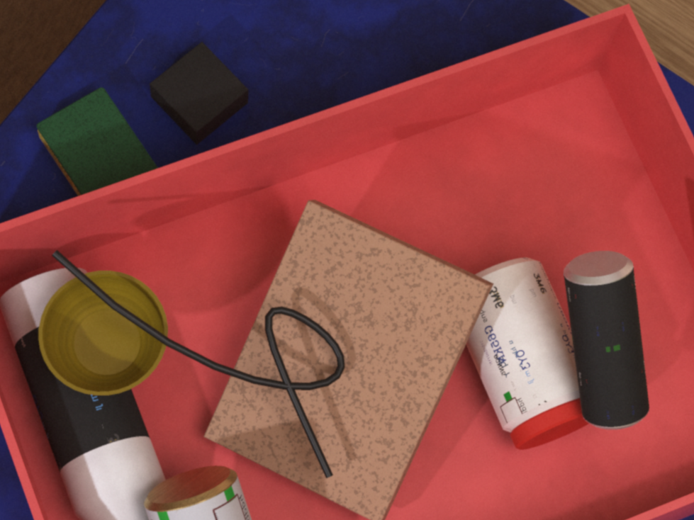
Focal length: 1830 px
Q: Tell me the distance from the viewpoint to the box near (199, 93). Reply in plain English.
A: The box near (199, 93) sits 158cm from the camera.
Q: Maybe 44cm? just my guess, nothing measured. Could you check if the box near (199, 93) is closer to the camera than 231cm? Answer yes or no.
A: Yes
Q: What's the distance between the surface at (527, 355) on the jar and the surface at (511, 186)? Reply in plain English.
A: The segment joining the surface at (527, 355) on the jar and the surface at (511, 186) has a length of 19cm.
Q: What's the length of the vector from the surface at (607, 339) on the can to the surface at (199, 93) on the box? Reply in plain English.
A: Straight-line distance, the surface at (607, 339) on the can to the surface at (199, 93) on the box: 43cm.
